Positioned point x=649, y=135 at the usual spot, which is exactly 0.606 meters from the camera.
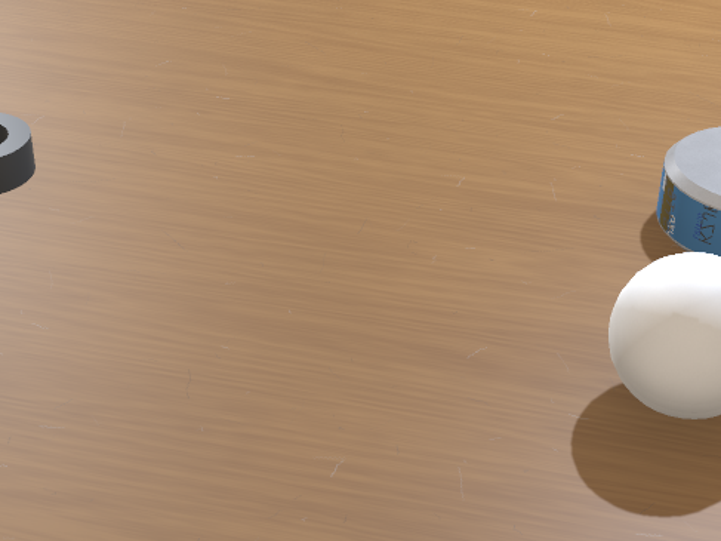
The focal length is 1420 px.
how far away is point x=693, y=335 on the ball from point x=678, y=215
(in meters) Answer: 0.119
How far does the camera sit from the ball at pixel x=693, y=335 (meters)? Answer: 0.41
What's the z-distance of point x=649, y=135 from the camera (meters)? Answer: 0.606
